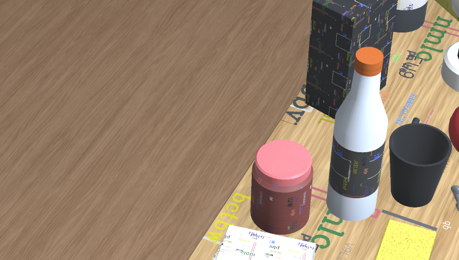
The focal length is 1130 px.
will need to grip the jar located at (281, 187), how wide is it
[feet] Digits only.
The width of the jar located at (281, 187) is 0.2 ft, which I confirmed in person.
0.2
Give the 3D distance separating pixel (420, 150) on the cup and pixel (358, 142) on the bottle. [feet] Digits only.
0.4
